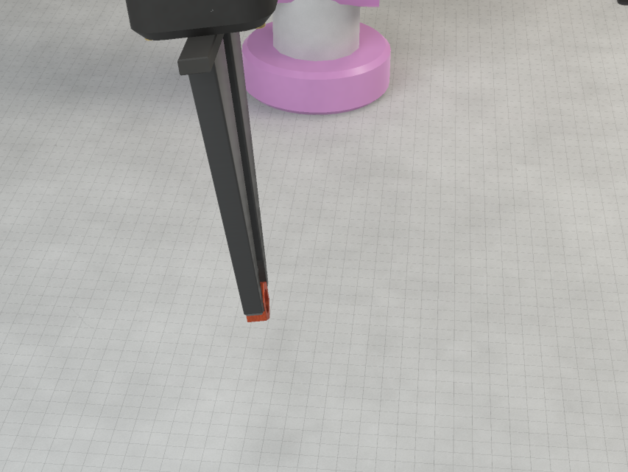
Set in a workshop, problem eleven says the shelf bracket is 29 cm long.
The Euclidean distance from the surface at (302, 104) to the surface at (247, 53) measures 6.3 cm.
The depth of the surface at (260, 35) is 108.7 cm.
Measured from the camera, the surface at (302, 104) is 104.1 cm away.
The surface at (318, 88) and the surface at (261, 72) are 4.6 cm apart.
